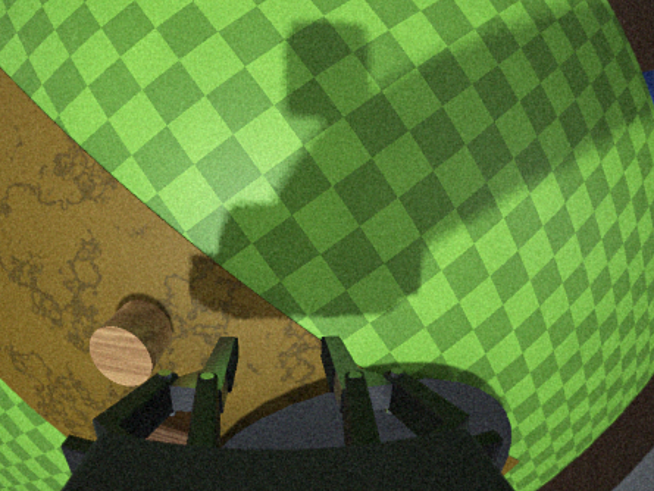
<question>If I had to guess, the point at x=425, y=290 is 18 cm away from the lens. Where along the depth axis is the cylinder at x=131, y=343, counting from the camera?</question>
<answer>14 cm</answer>
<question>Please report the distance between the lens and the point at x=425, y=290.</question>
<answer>19.3 cm</answer>
